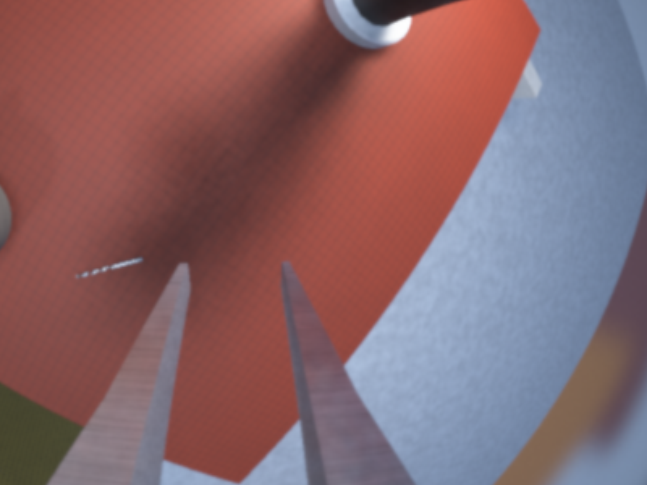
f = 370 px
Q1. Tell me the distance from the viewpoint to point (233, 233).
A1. about 30.6 cm

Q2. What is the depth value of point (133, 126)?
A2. about 24.8 cm

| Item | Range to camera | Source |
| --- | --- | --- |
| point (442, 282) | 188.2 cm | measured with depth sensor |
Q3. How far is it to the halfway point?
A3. 94.1 cm

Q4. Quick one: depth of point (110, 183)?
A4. about 25.7 cm

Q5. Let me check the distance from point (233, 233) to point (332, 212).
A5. about 9.8 cm

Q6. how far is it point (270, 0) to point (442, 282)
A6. about 178.1 cm

